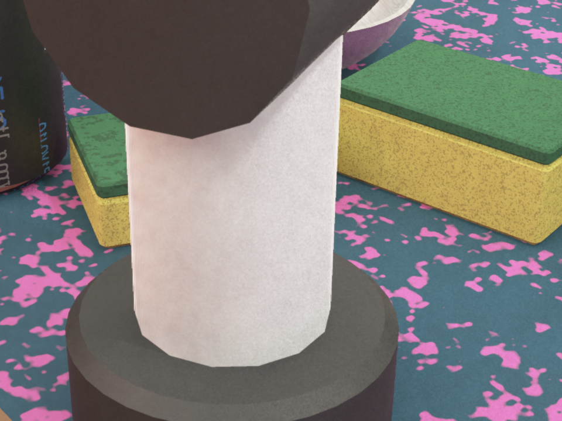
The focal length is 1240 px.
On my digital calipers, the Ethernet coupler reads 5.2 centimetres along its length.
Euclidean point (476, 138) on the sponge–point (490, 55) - 16.8 centimetres.
